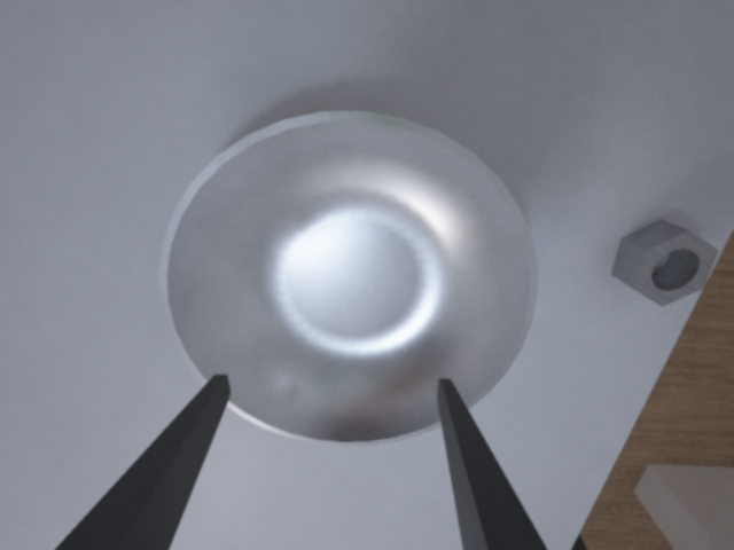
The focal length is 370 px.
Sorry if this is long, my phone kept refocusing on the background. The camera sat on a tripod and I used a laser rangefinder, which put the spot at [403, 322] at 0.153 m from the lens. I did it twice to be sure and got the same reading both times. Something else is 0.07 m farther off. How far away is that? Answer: That would be 0.223 m.
